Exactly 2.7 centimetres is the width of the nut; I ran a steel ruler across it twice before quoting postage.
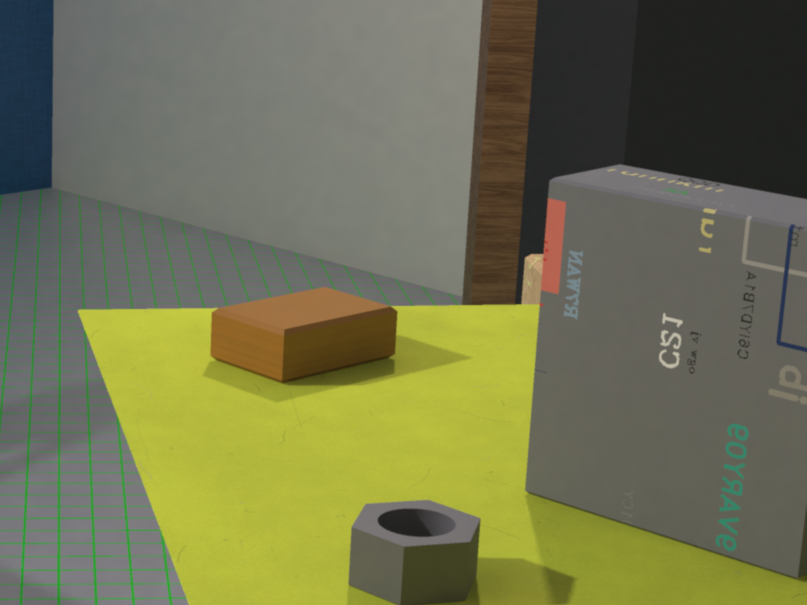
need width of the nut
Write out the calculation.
Actual size ≈ 2.7 cm, as given
Answer: 2.7 cm
